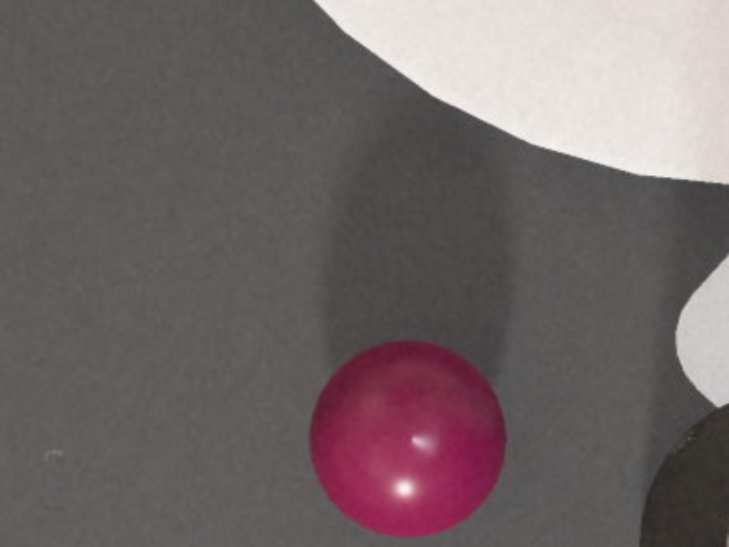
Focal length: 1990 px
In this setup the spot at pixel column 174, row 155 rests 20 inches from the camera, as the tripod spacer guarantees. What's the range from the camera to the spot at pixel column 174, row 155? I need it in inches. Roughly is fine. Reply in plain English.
You said it's 20 inches.
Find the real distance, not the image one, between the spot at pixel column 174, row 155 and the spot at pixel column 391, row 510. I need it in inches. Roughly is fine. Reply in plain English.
It comes to 4 inches.
